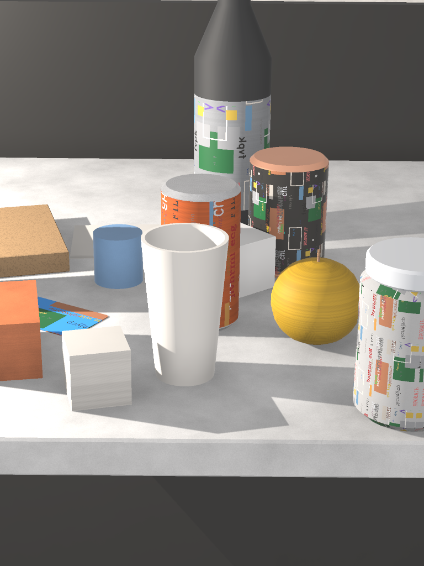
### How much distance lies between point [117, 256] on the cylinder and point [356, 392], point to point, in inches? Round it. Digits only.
12

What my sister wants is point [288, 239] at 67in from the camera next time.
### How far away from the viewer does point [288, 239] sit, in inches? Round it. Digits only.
41

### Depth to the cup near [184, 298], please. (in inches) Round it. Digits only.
33

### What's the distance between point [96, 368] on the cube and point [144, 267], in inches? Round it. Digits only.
3

